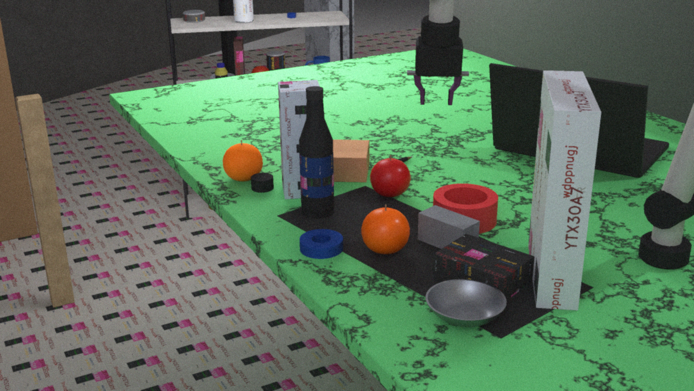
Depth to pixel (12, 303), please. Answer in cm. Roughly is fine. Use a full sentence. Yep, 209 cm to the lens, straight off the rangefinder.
Relative to the camera, pixel (12, 303) sits at a depth of 209 cm.
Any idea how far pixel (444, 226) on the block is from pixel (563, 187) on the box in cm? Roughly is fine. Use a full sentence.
Going straight from pixel (444, 226) on the block to pixel (563, 187) on the box covers 21 cm.
